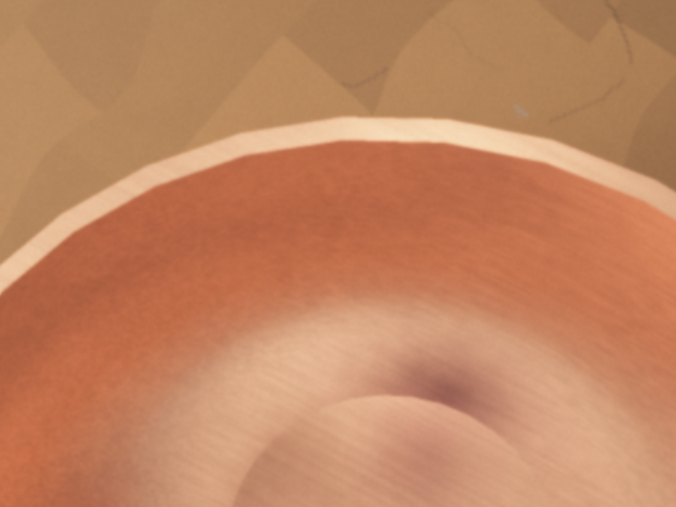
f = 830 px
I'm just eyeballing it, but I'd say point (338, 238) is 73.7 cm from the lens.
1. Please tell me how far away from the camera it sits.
14 cm.
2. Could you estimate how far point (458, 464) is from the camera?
15.7 cm.
